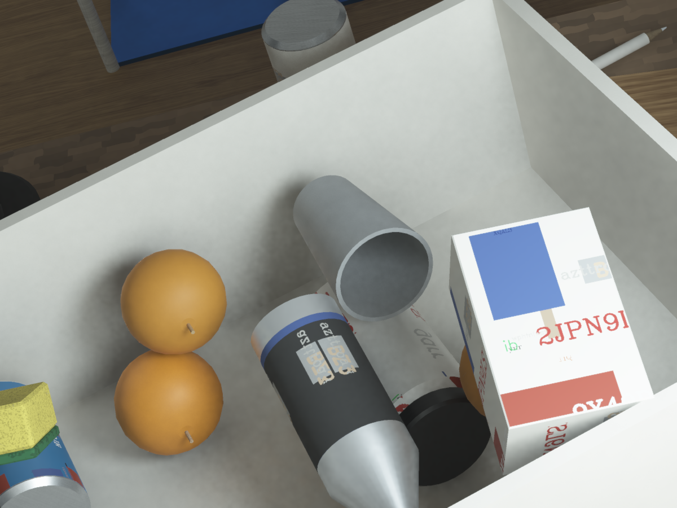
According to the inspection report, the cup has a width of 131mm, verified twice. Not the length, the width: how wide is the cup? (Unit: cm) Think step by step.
True size ≈ 13.1 cm (as stated)
So the width is 13.1 cm.
